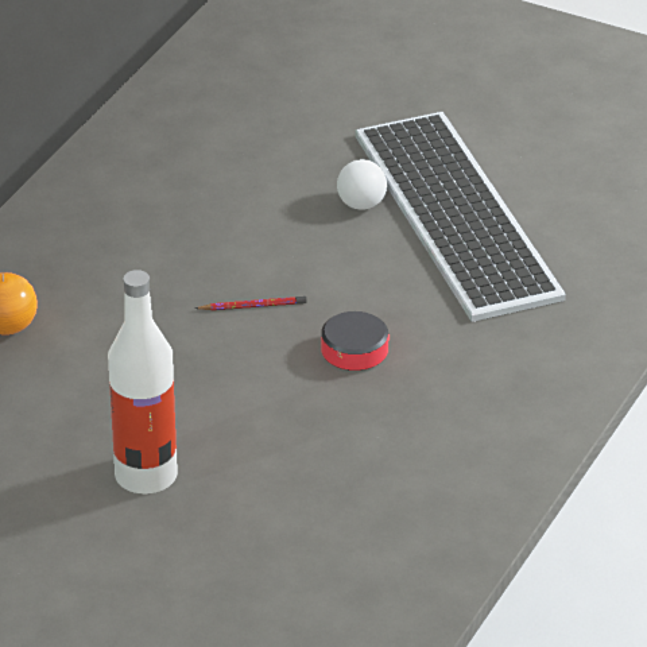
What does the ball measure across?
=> 0.06 m
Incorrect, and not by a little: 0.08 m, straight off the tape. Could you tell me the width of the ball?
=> 0.08 m
